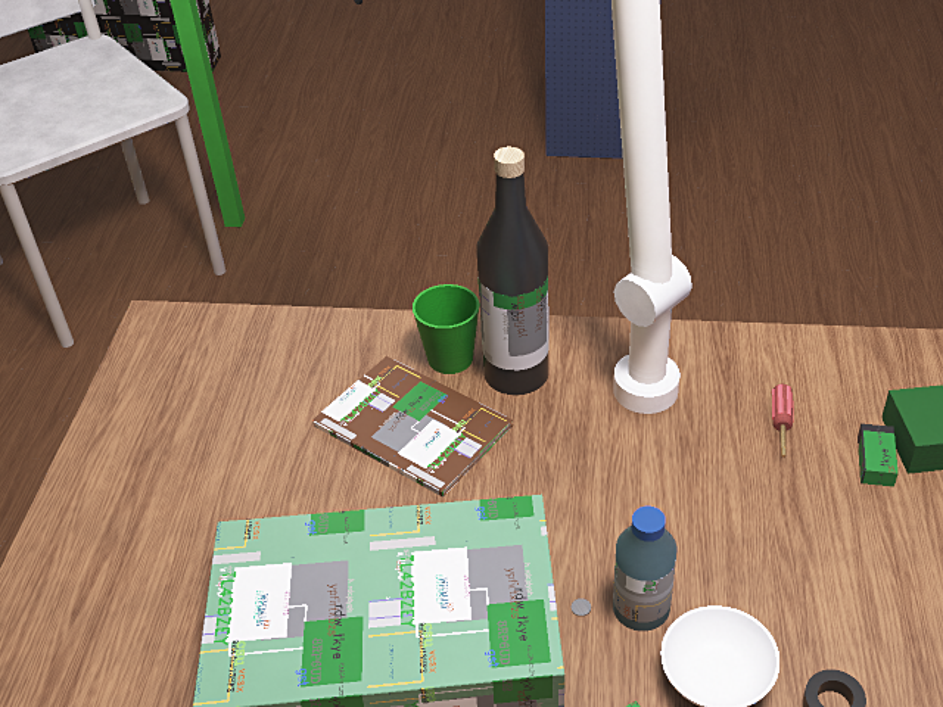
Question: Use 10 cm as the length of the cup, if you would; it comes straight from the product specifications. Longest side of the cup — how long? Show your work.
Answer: Physical size = 10.0 cm (as stated)
There's nothing to calculate: the length is 10.0 cm.
